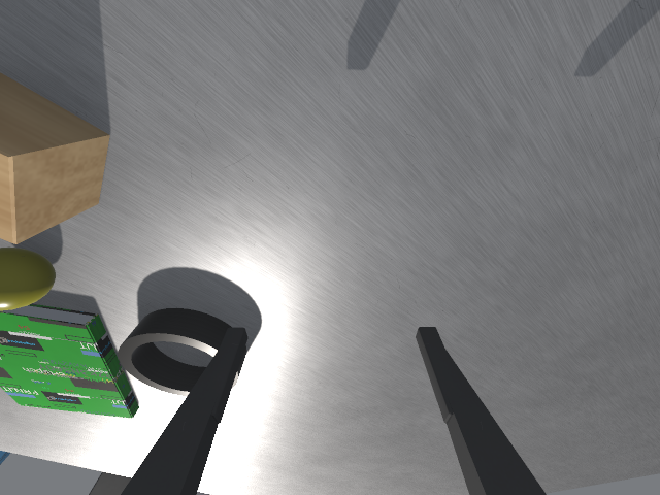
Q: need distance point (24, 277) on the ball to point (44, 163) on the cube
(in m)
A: 0.1 metres.
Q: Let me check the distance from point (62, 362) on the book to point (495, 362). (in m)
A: 0.4 metres.
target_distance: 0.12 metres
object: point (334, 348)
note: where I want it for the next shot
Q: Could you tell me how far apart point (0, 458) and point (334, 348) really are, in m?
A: 1.76 metres.
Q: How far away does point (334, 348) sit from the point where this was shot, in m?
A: 0.22 metres.
